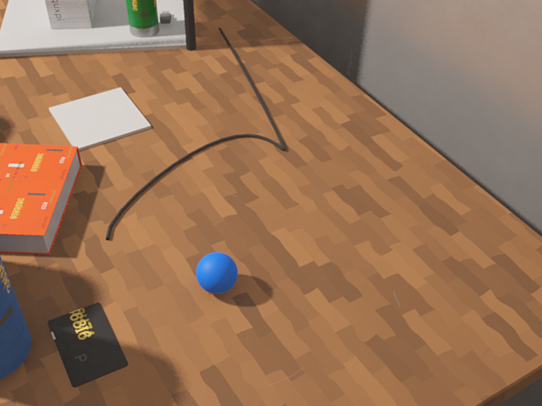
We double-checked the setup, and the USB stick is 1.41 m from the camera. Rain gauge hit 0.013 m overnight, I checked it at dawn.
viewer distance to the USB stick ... 1.41 m.
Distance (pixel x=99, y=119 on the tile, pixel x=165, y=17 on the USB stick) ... 0.354 m.
